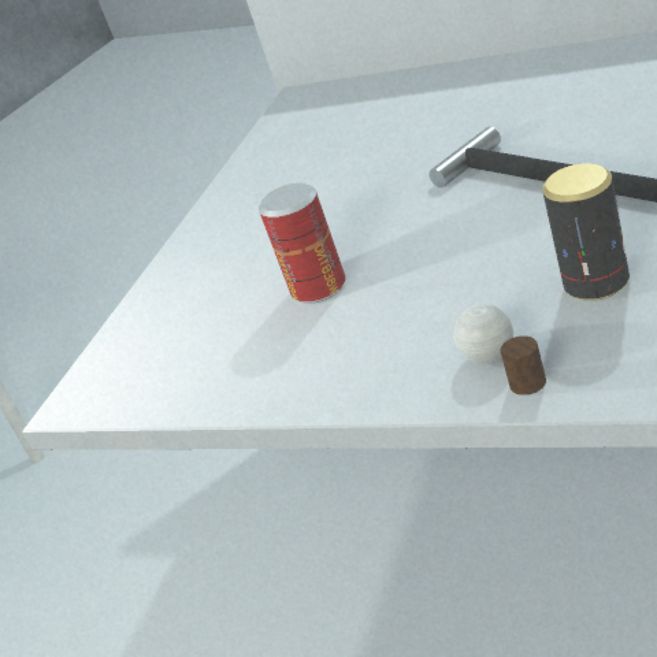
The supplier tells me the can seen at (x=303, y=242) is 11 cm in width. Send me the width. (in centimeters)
11
